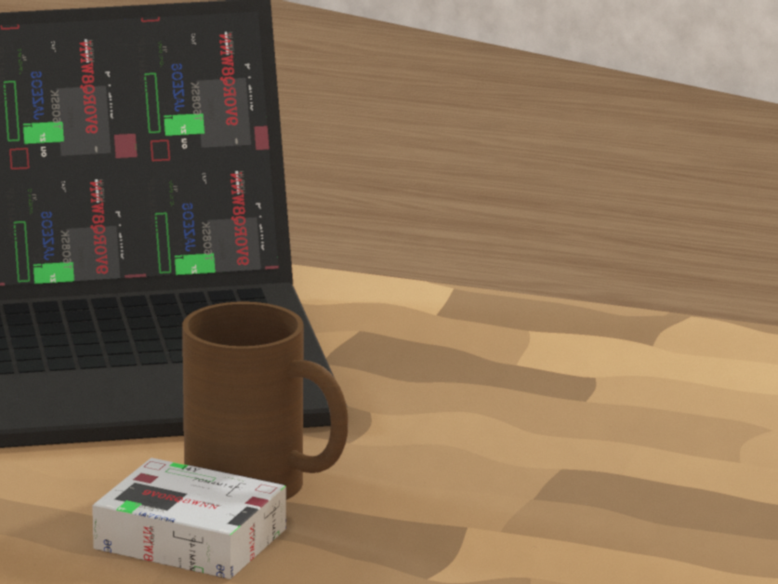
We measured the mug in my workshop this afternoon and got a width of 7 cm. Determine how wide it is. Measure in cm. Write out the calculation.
Real size = 7.0 cm, as given
So the width is 7.0 cm.
